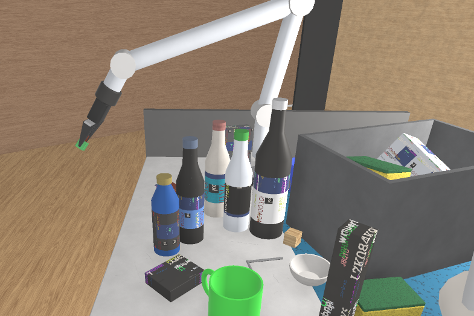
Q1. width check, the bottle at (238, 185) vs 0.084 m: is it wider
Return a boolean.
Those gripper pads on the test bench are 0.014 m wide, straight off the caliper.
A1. false

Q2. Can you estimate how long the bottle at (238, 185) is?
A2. 0.234 m

